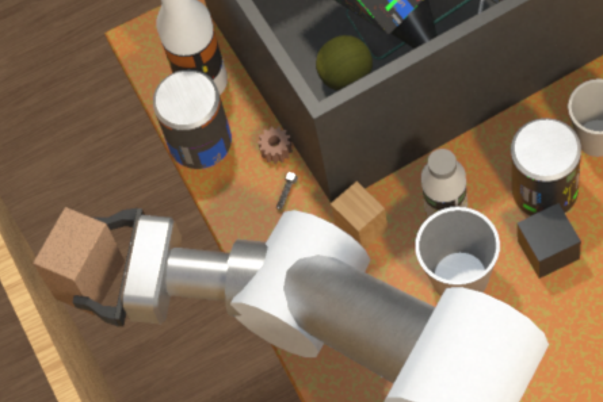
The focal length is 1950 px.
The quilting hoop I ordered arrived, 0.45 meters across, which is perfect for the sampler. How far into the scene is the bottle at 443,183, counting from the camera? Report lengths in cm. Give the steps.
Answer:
Physical size ~ 4.6 cm
Edge pixels: (422, 185), (465, 180)
Size in the image = sqrt((465 - 422)**2 + (185 - 180)**2) = 43 px
Distance from the camera = focal length * physical size / size in the image = 1950 * 4.6 / 43 = 208.6 cm
